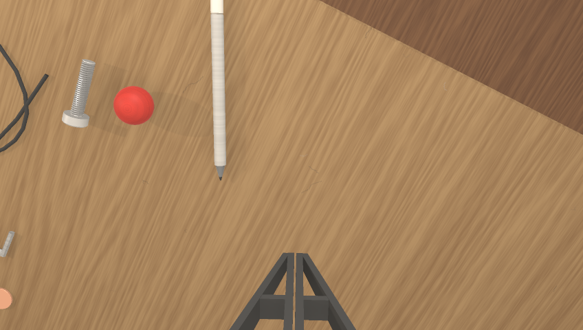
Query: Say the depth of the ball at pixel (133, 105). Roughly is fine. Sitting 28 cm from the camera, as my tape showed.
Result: 28 cm
